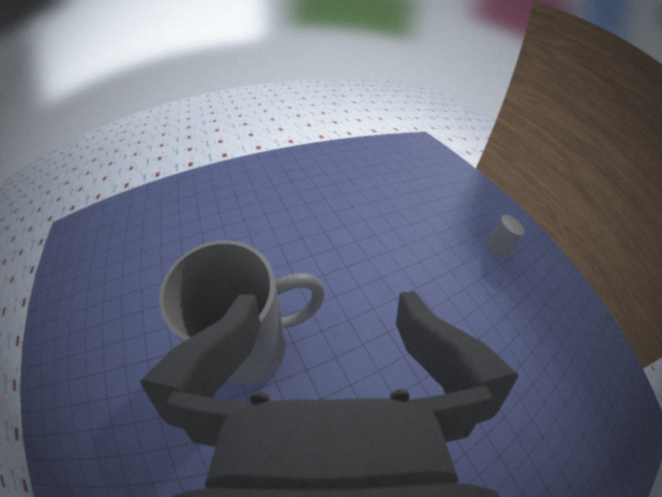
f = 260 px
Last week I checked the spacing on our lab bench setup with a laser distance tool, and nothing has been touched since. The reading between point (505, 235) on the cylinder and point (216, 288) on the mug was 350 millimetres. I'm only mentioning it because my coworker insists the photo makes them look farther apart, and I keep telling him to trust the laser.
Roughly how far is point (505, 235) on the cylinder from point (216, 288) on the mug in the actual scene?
350 millimetres
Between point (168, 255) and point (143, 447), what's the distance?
220 millimetres
